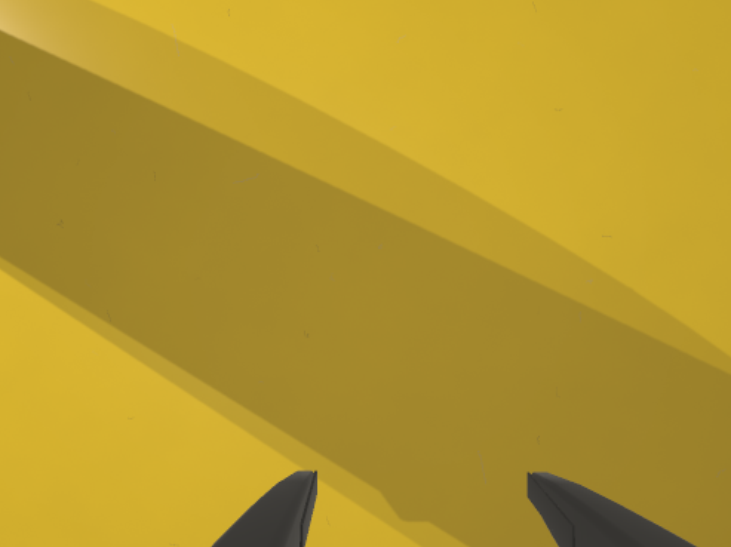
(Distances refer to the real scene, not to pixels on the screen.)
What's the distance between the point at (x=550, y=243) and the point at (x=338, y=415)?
120 millimeters
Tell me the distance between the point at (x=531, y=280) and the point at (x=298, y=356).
108 millimeters
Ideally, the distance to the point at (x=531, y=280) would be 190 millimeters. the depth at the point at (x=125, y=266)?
210 millimeters
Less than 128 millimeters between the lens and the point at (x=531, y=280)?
No
